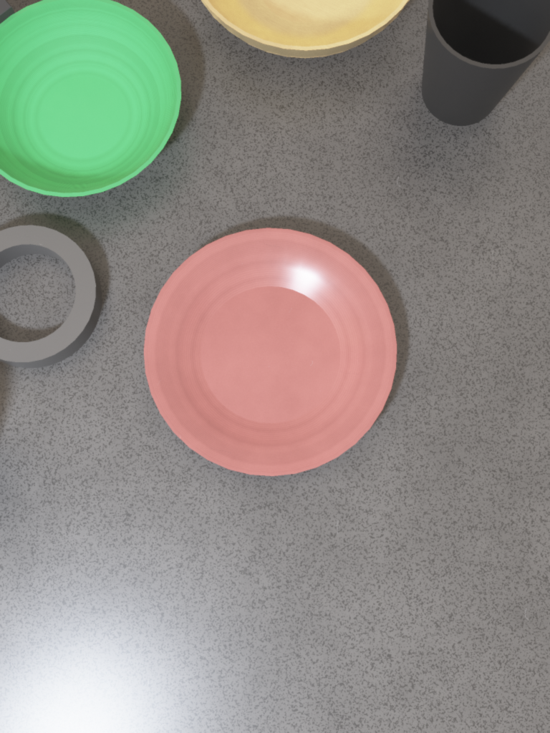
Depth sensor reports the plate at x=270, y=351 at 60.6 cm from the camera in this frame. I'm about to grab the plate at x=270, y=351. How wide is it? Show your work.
Depth = 60.6 cm (your figure)
Endpoints: (148, 321), (392, 382)
Span in the image = sqrt((392 - 148)^2 + (382 - 321)^2) = 252 px
Focal length: about 890 px
Physical span = depth * span in the image / focal length = 60.6 * 252 / 890 = 17.2 cm
